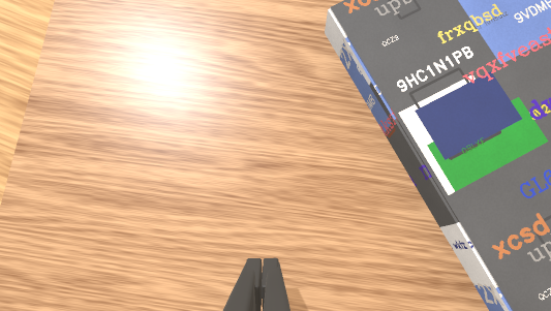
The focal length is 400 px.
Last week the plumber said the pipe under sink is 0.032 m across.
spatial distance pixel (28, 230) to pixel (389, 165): 0.158 m
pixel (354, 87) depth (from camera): 0.182 m
